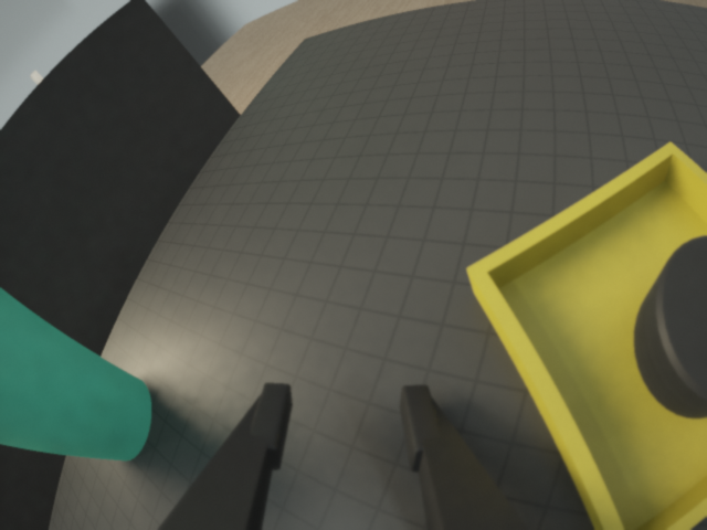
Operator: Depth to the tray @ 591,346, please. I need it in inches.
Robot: 3.6 inches
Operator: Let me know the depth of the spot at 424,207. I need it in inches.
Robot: 5.9 inches
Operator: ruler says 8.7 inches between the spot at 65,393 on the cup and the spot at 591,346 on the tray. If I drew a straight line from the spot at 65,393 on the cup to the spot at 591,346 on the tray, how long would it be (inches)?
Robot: 8.7 inches
